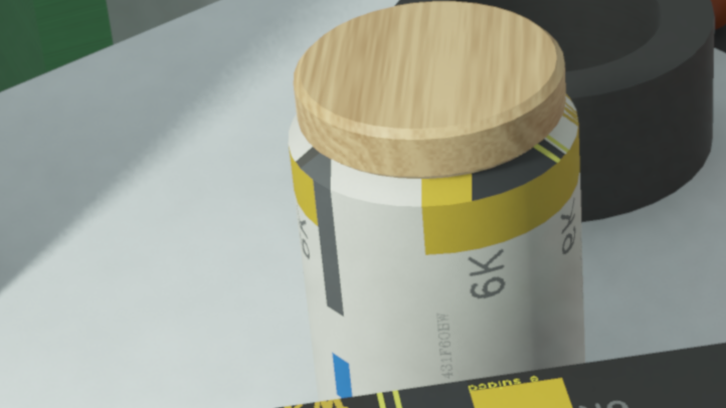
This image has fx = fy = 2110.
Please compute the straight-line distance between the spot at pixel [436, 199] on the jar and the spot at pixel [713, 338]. about 145 millimeters
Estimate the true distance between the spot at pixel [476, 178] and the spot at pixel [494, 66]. about 33 millimeters
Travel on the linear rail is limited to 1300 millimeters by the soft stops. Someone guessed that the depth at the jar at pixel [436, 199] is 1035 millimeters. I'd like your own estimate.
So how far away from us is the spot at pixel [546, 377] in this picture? about 519 millimeters
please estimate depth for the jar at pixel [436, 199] about 536 millimeters
